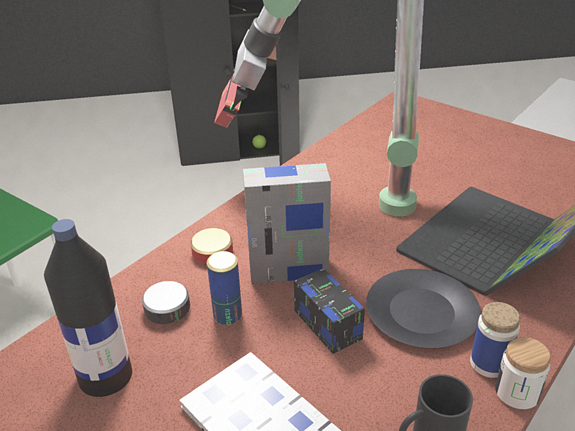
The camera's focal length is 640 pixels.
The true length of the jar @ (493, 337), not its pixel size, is 125 millimeters.
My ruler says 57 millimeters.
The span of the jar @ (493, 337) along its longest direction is 57 millimeters.
